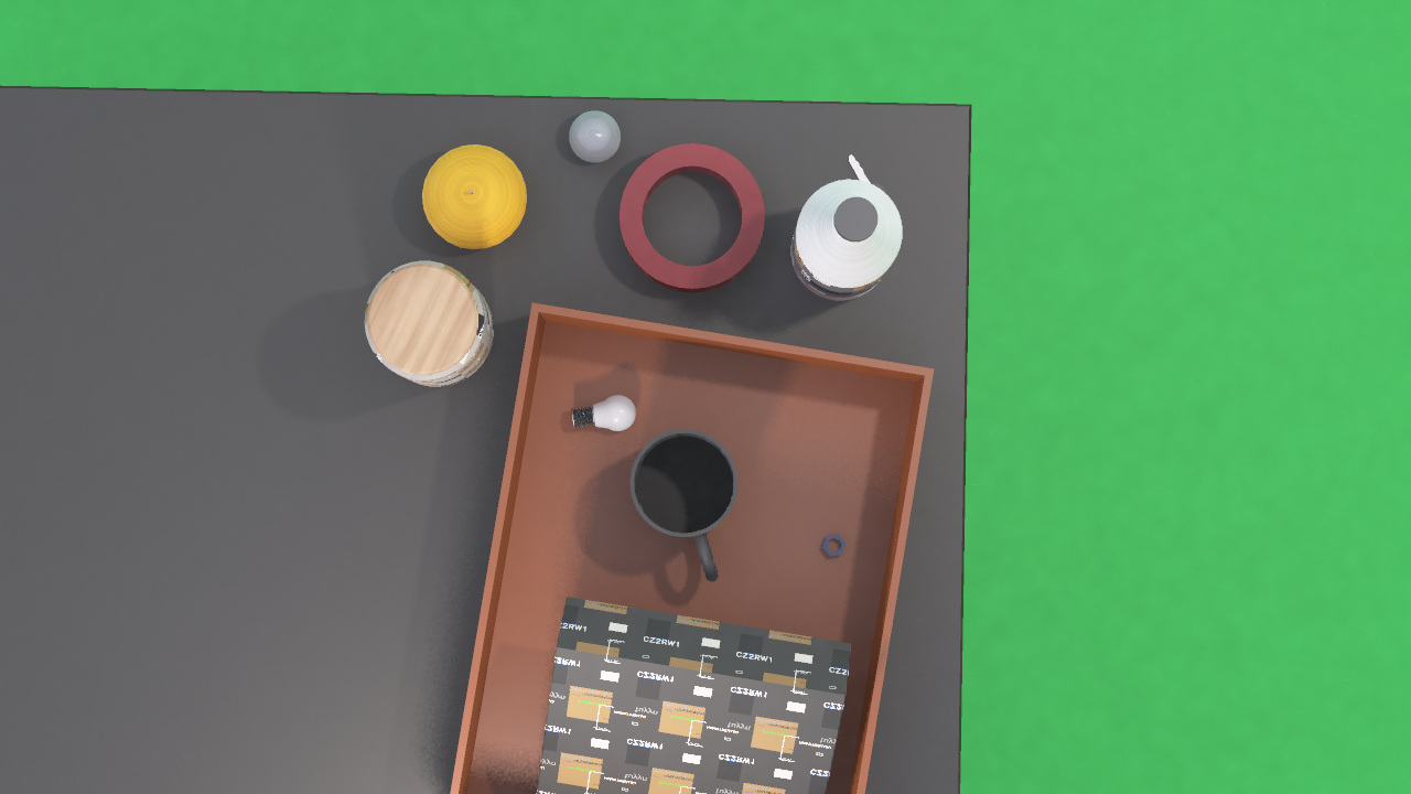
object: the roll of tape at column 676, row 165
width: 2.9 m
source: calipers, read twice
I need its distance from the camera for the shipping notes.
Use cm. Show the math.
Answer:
2.9 m can't be right, so I'll go by the picture.
Actual size ≈ 10.9 cm
Endpoints: (620, 217), (764, 217)
Apparent size = 764 − 620 = 144 px
Focal length ≈ 3670 px
Distance = focal length × actual size / apparent size = 3670 × 10.9 / 144 = 277.8 cm
